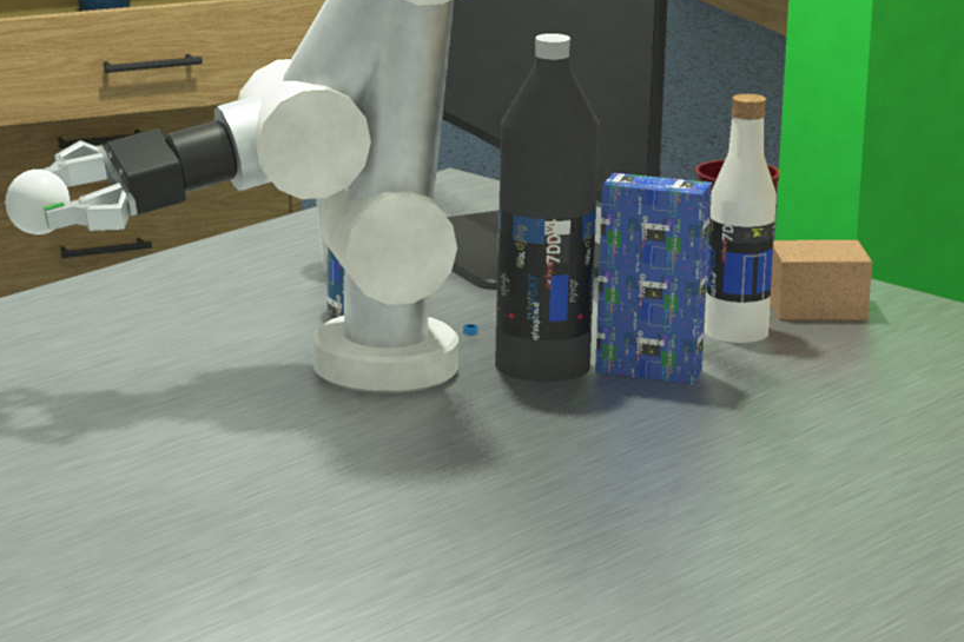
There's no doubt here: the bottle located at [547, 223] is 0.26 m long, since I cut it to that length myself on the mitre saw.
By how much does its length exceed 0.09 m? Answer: 0.17 m
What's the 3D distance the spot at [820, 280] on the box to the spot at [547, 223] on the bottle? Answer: About 0.29 m
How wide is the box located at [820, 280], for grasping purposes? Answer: About 0.08 m
